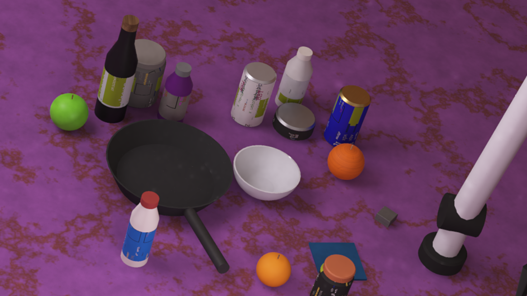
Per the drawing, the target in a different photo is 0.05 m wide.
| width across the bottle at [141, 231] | 0.05 m |
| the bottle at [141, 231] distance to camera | 2.28 m |
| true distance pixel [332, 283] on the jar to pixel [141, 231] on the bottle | 0.34 m |
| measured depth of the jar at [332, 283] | 2.32 m |
